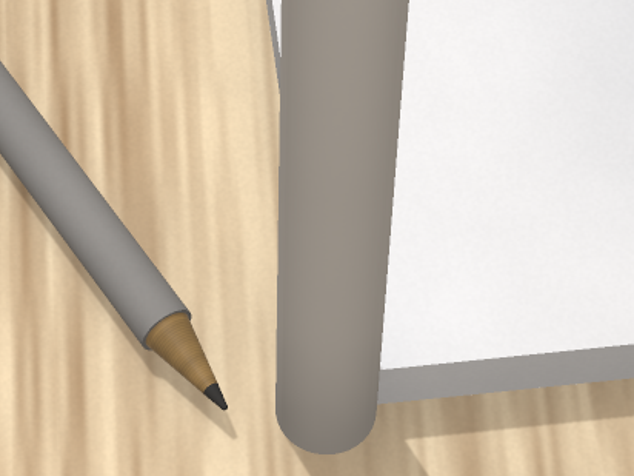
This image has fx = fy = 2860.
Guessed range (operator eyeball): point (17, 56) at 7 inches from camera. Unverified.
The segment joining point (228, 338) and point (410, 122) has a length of 2 inches.
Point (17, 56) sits 19 inches from the camera.
